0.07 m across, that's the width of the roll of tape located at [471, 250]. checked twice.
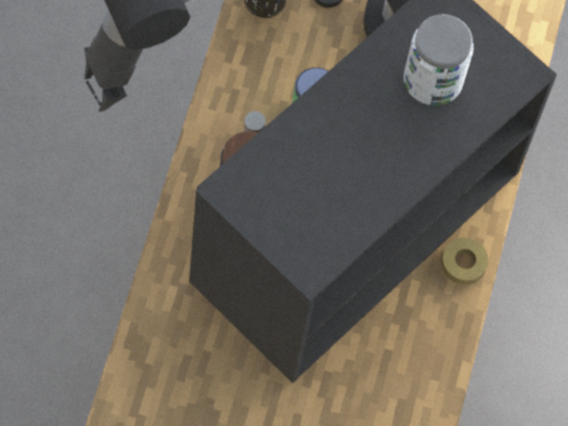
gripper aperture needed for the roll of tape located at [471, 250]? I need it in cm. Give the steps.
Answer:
Real size = 7.0 cm (from the question)
No estimate is needed, so the answer is 7.0 cm.
